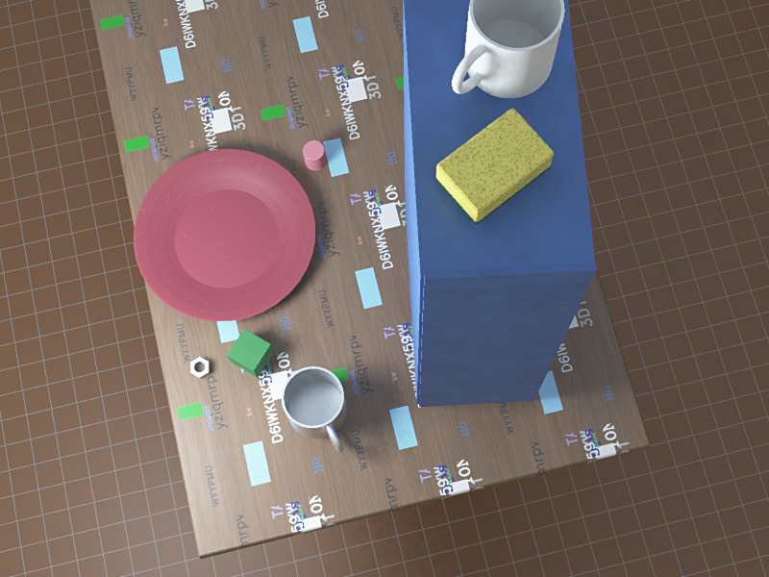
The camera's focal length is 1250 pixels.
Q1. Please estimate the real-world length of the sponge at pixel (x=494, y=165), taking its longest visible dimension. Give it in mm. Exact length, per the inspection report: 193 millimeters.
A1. From what you told me, 193 millimeters.

